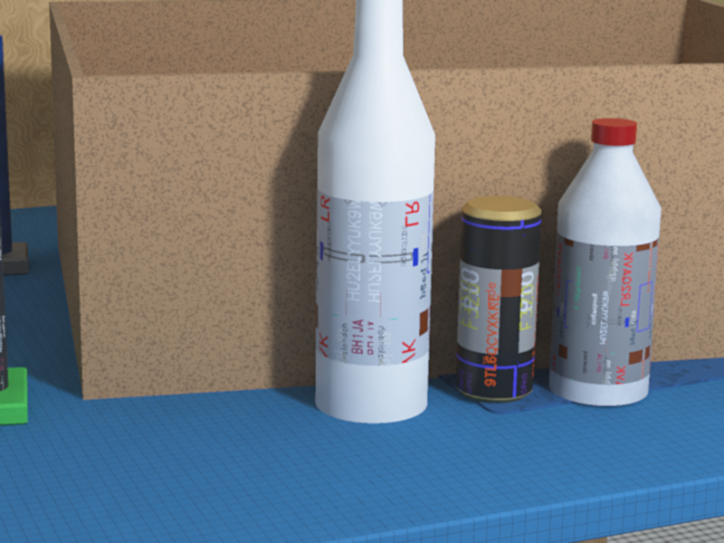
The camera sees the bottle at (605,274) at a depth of 1.075 metres.
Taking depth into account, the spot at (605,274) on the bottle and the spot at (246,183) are 0.246 metres apart.
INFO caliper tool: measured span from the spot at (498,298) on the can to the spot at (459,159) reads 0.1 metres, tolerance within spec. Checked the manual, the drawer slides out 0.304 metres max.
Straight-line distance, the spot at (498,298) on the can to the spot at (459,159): 0.1 metres.
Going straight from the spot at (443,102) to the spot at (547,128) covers 0.075 metres.
